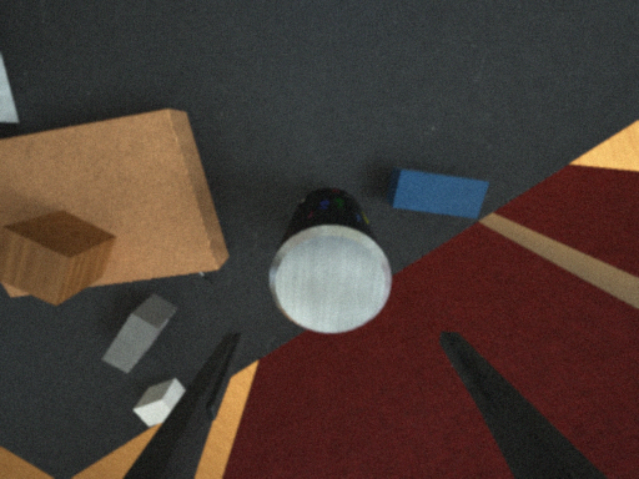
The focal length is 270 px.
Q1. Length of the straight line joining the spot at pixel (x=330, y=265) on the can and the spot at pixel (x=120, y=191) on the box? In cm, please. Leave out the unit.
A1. 19.6

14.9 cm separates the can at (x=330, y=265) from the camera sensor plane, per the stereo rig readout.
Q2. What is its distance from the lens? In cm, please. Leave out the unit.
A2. 14.9

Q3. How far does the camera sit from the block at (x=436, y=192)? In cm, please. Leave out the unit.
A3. 23.4

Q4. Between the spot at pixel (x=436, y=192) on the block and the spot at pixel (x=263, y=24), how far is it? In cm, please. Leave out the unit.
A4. 19.9

